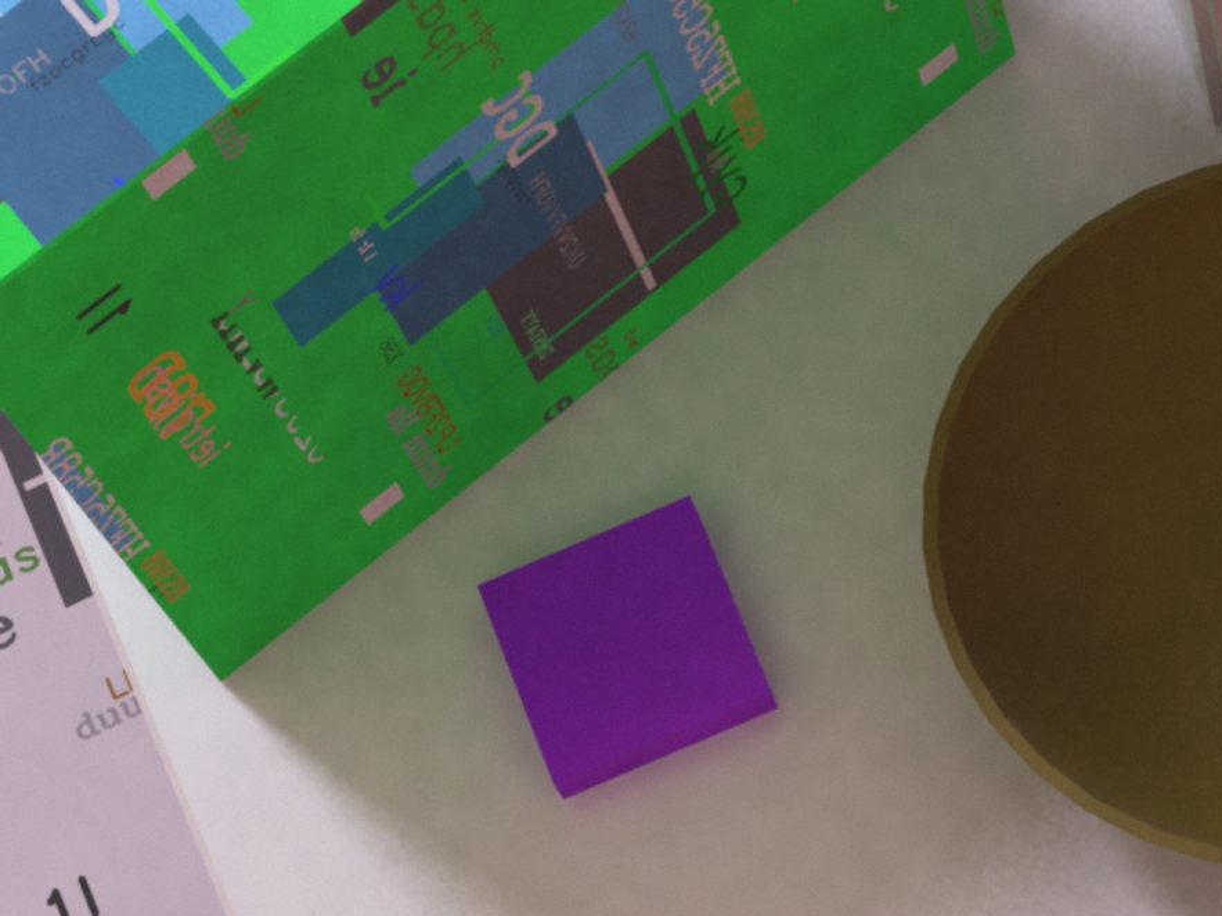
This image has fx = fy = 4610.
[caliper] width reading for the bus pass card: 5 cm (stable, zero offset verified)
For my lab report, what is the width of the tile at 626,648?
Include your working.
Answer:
Depth: about 93.5 cm
Edges: (519, 692), (734, 601)
Size in pixels = sqrt((734 - 519)^2 + (692 - 601)^2) = 233 px
True size = depth * size in pixels / focal length = 93.5 * 233 / 4610 = 4.7 cm
